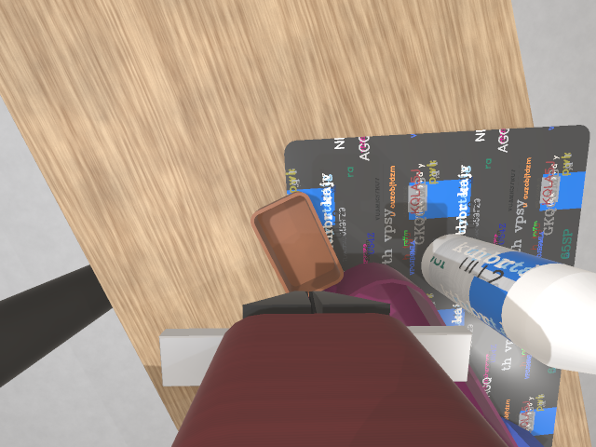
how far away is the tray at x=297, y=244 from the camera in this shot Roughly 265 millimeters
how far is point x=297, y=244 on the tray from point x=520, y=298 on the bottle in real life Roughly 183 millimeters
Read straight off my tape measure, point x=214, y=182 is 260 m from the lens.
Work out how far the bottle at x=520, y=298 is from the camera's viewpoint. Roughly 164 millimeters
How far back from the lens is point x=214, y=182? 260 m can't be right. It looks like about 255 millimeters.
